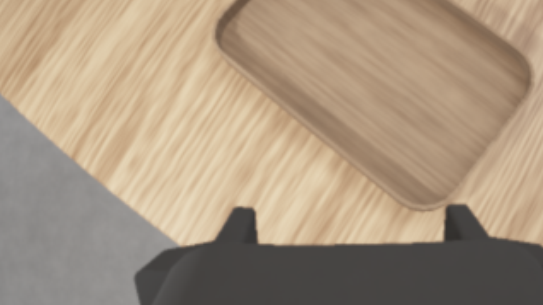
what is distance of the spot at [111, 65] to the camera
48 cm

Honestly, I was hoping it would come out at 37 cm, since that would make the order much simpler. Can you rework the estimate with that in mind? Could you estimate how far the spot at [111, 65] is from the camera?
48 cm

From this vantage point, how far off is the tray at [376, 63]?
41.9 cm

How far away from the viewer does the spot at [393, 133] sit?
40.3 cm

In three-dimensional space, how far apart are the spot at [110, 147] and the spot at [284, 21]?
19.9 cm

